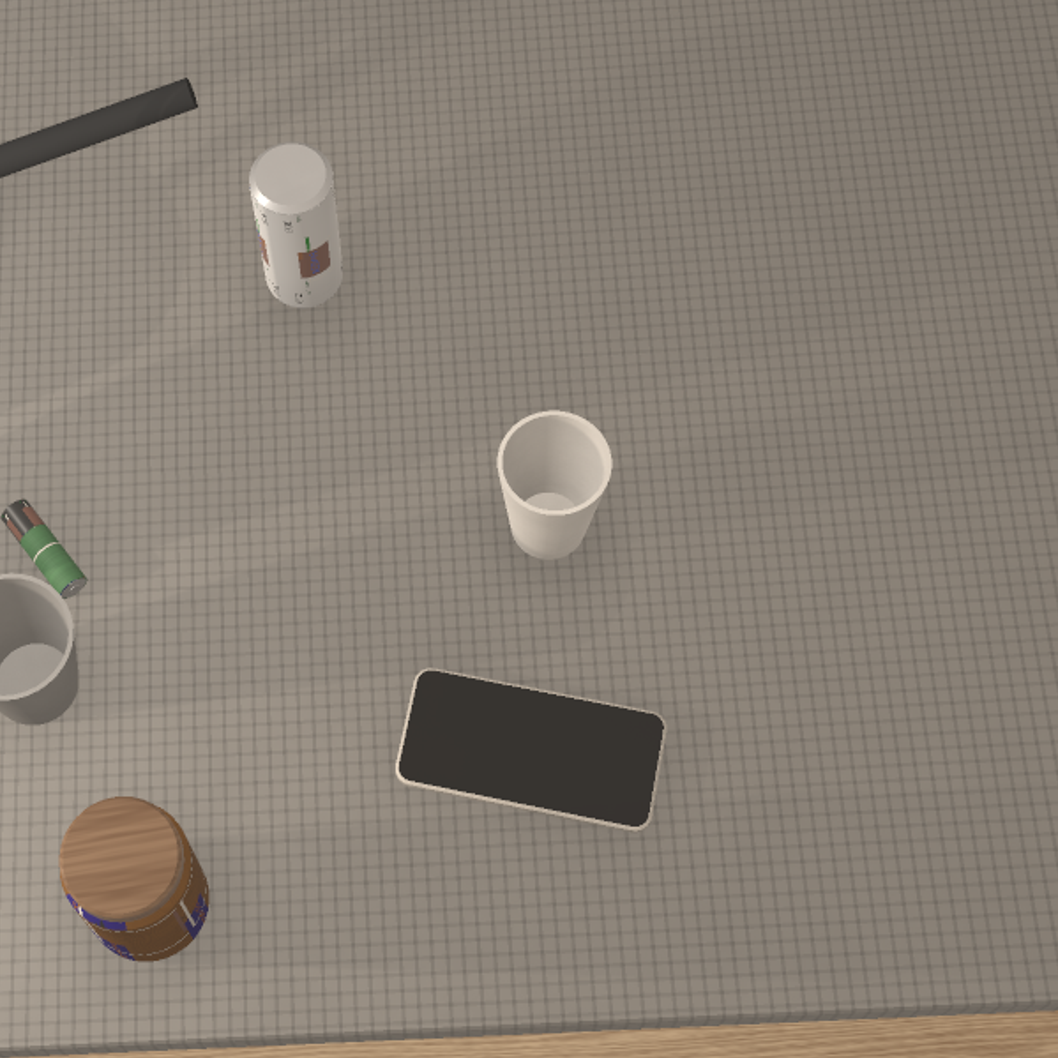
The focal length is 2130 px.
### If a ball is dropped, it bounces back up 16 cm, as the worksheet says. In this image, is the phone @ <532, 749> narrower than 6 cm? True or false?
False.

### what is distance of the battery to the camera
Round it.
138 cm.

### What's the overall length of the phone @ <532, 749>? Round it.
16 cm.

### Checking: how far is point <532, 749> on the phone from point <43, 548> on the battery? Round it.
34 cm.

